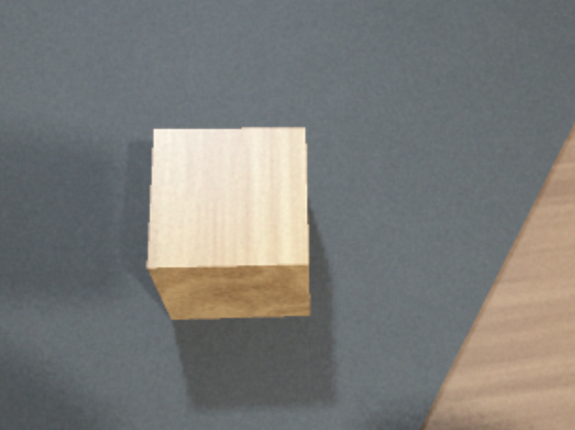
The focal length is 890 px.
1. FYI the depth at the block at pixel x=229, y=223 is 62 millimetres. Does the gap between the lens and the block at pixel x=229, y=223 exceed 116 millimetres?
No.
